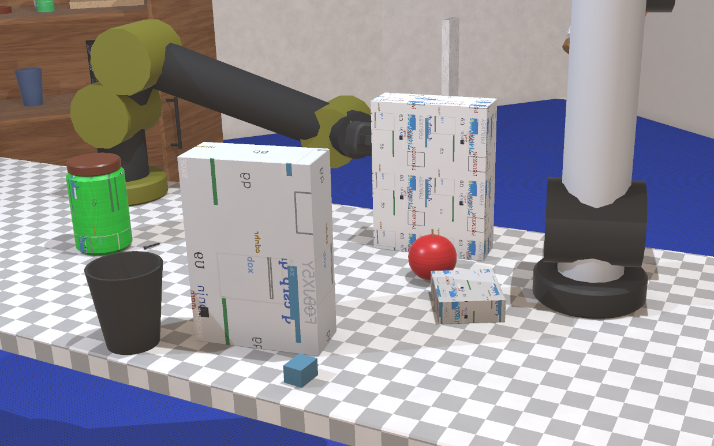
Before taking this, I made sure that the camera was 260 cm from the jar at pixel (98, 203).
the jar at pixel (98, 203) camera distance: 260 cm
